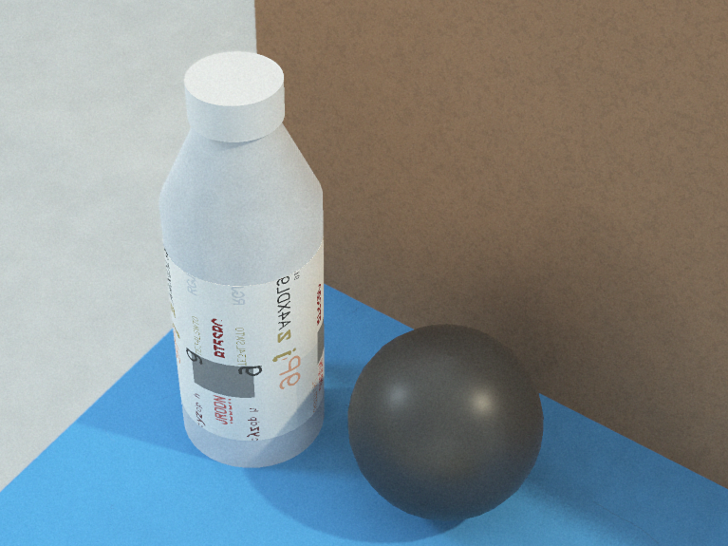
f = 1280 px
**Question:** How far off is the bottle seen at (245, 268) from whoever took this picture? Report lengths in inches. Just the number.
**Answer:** 15.8

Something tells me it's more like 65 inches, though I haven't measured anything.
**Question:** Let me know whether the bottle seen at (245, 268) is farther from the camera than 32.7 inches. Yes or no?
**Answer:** No

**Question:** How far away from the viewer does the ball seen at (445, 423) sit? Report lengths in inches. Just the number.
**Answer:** 16

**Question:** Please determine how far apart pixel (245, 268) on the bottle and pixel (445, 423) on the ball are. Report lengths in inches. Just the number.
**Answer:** 3.1

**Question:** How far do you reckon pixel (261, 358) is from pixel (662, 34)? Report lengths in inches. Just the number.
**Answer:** 6.5

